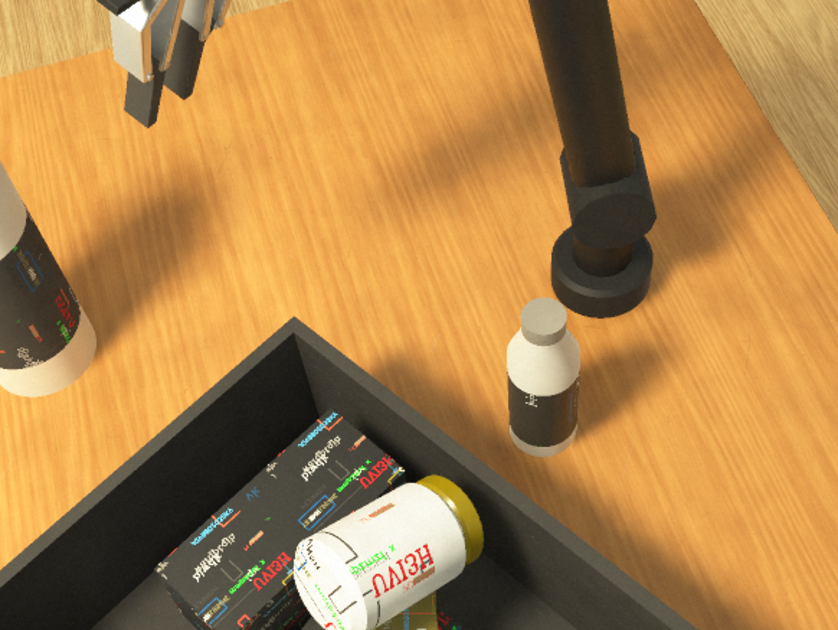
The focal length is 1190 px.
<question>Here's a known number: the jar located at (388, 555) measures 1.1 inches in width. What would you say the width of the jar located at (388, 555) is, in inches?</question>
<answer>1.1 inches</answer>
